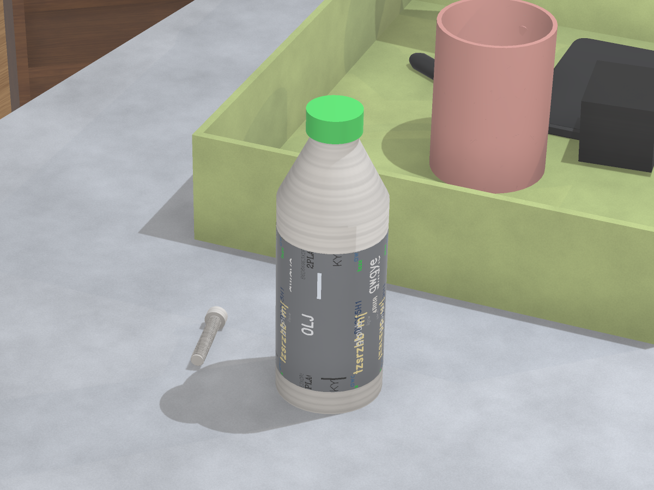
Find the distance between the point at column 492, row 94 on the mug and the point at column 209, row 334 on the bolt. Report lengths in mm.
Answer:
257 mm
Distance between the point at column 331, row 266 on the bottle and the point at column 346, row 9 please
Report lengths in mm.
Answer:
413 mm
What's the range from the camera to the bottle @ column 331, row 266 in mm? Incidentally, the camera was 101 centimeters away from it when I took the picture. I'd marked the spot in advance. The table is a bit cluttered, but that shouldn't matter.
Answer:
1010 mm
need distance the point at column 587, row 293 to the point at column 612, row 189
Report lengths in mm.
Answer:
167 mm
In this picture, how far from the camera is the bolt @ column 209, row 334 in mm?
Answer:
1108 mm
